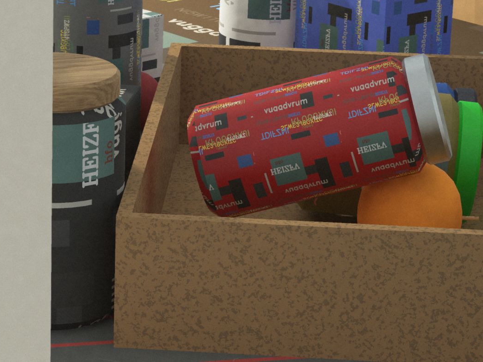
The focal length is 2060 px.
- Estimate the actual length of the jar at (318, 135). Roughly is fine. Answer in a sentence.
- That's around 15 cm.
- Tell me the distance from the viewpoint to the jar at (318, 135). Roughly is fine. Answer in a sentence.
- That's 117 cm.
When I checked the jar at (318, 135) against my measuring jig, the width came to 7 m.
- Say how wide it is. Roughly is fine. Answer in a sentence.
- That 7 m doesn't fit this picture. I'd estimate 7 cm.
